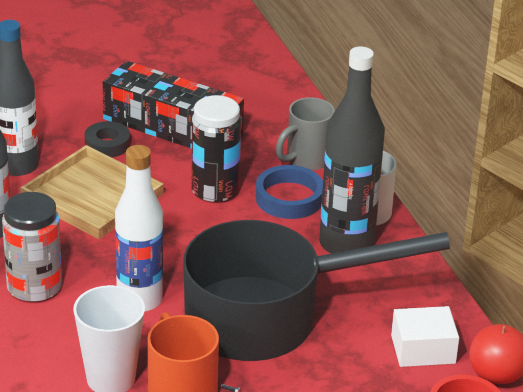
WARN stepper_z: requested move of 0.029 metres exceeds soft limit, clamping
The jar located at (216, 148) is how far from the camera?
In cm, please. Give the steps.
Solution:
Physical size ≈ 15.0 cm
Edges: (214, 201), (217, 95)
Size in the image = sqrt((217 - 214)^2 + (201 - 95)^2) = 106 px
Focal length ≈ 1740 px
Distance = focal length * physical size / size in the image = 1740 * 15.0 / 106 = 246.2 cm
